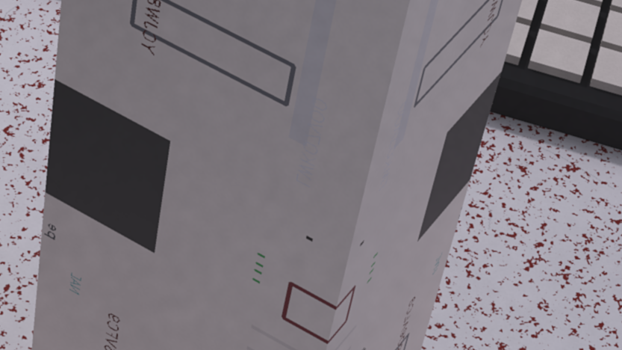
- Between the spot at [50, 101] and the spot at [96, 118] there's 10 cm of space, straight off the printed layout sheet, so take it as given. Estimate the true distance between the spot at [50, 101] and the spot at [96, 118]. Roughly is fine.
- 10 cm
